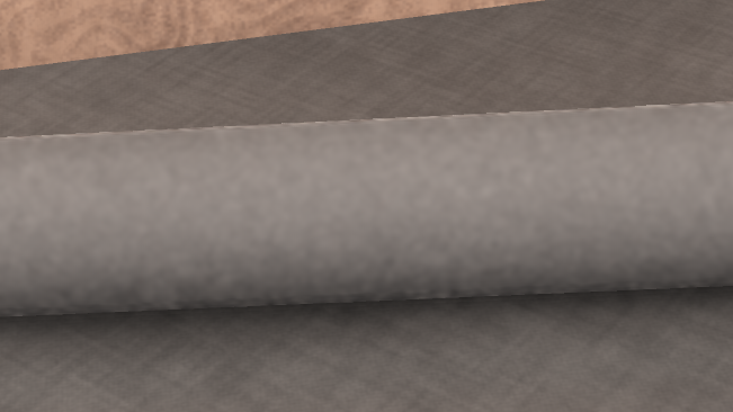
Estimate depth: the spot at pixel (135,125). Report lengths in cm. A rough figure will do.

30 cm.

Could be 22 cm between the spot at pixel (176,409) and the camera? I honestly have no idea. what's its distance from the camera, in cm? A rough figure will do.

24 cm.

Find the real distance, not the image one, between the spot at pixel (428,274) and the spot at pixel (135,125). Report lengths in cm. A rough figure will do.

8 cm.

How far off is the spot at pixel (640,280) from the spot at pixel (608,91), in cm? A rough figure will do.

6 cm.

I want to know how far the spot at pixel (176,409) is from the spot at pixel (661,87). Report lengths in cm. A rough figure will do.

11 cm.

